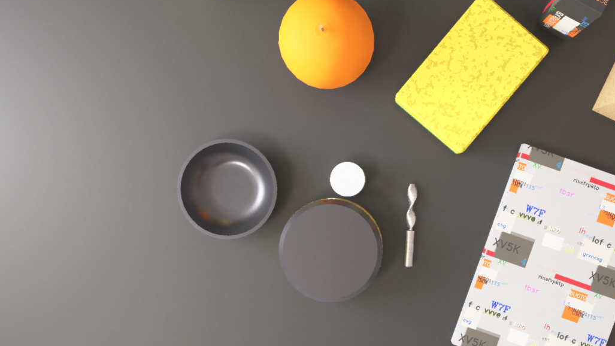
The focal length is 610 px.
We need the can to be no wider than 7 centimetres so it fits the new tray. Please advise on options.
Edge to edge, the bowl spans 8 centimetres.
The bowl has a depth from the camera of 52 centimetres.
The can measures 8 centimetres across.
